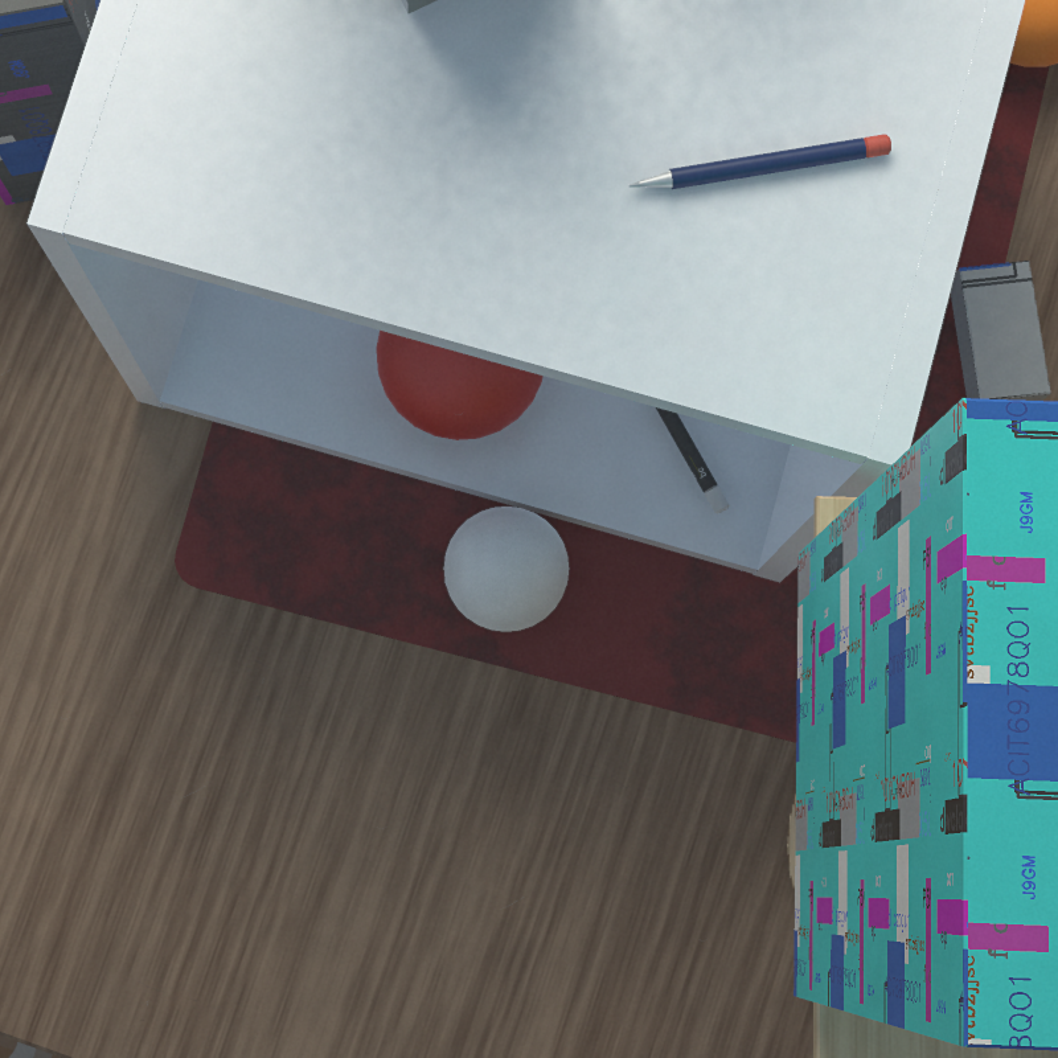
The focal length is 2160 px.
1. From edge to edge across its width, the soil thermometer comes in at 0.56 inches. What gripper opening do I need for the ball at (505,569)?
2 inches
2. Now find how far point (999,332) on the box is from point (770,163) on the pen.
12 inches
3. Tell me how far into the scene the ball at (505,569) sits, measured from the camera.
38 inches
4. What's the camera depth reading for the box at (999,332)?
40 inches
